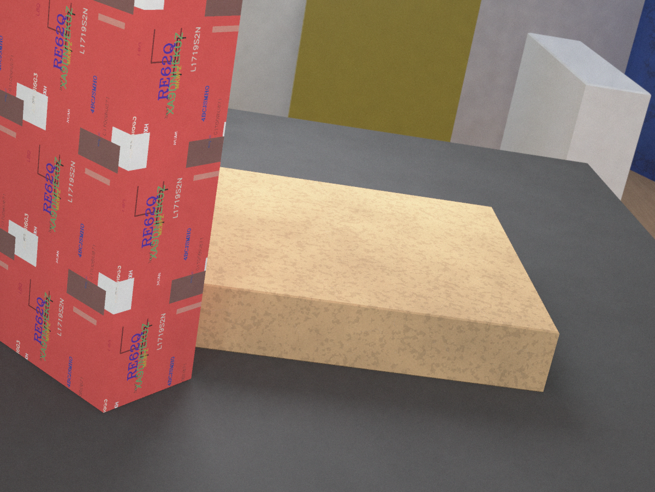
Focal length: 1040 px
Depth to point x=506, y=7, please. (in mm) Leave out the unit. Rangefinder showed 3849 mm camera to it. 3849
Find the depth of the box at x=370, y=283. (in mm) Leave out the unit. 566
